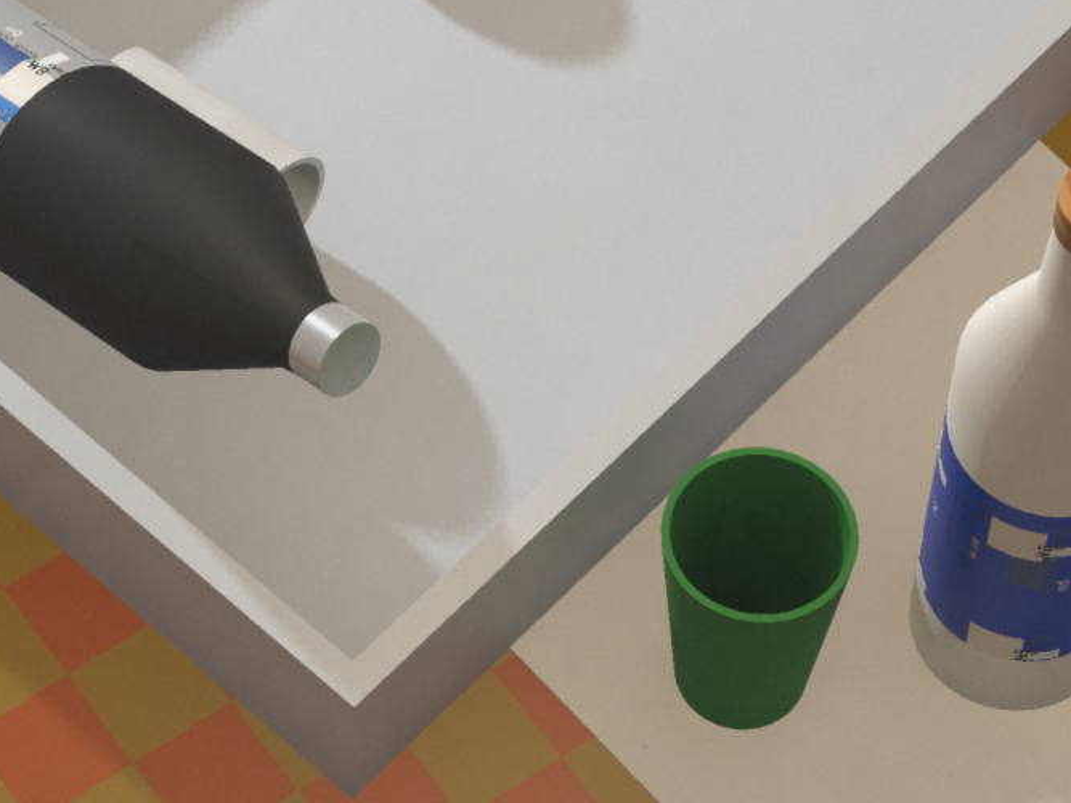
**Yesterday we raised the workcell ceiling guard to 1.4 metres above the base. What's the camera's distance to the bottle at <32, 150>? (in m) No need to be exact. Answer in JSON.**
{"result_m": 2.2}

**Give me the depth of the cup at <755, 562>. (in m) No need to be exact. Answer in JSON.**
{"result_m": 2.2}

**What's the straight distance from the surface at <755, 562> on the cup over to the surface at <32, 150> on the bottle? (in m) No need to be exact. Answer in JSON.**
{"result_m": 0.3}

